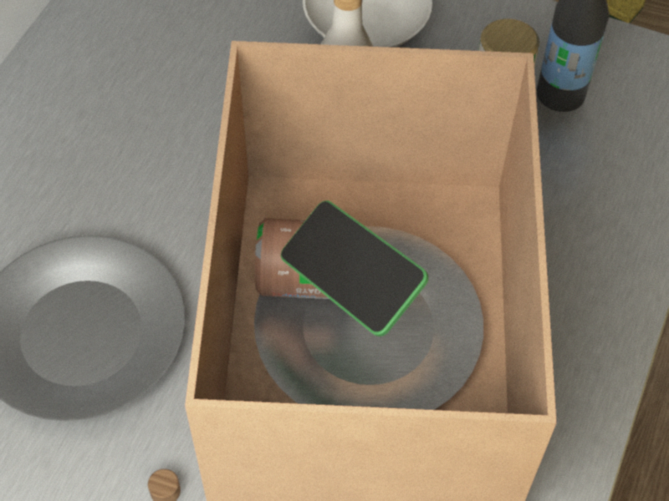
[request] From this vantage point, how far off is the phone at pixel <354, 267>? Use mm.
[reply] approx. 1114 mm
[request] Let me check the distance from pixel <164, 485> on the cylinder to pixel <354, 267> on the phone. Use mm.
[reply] approx. 277 mm
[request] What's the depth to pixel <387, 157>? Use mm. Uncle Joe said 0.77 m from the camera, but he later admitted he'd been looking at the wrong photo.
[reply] approx. 1297 mm
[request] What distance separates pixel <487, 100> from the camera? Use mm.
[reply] approx. 1209 mm
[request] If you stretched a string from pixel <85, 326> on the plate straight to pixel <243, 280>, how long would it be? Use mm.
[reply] approx. 174 mm
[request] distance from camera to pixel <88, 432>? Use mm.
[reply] approx. 1167 mm
